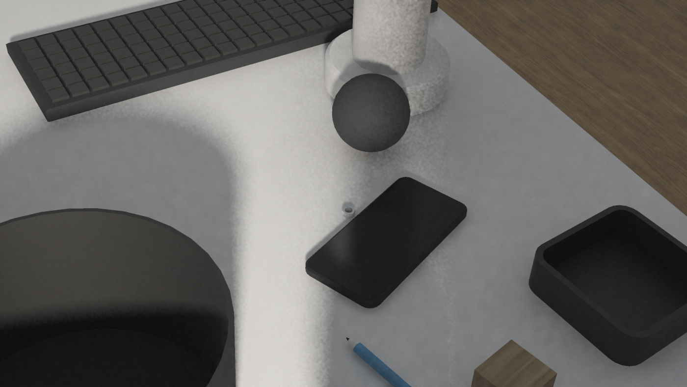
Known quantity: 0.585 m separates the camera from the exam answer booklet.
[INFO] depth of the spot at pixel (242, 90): 0.902 m
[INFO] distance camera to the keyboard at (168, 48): 0.922 m
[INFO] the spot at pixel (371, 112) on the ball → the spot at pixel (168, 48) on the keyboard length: 0.249 m
